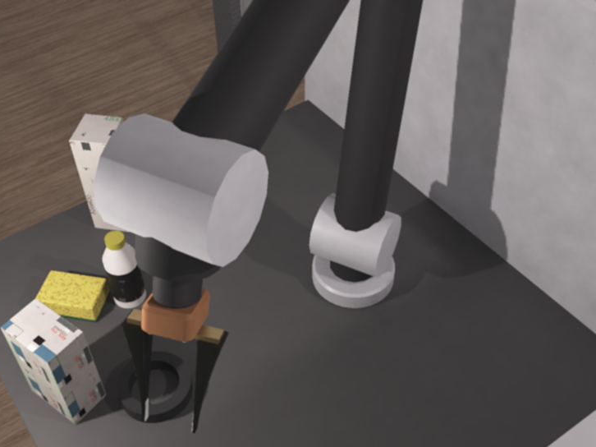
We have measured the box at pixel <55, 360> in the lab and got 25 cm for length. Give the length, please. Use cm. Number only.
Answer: 25
